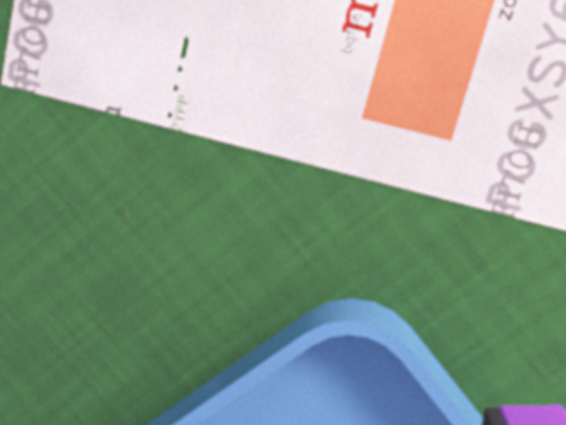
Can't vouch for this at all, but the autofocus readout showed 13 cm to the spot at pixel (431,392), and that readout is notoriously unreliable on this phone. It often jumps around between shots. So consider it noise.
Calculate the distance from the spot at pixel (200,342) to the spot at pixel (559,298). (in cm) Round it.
14 cm
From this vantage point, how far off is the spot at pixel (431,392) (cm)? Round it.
Its depth is about 37 cm.
